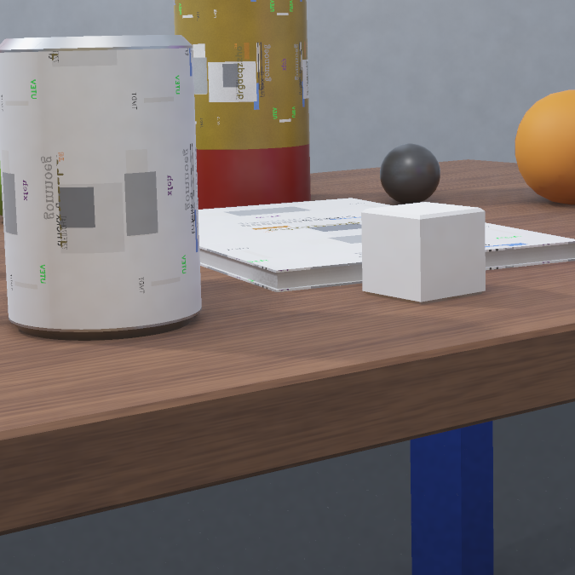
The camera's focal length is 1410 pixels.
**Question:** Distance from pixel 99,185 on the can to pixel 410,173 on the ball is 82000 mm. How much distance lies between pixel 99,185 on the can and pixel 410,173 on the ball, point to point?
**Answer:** It looks closer to 428 mm, so I'd double-check that 82000 mm.

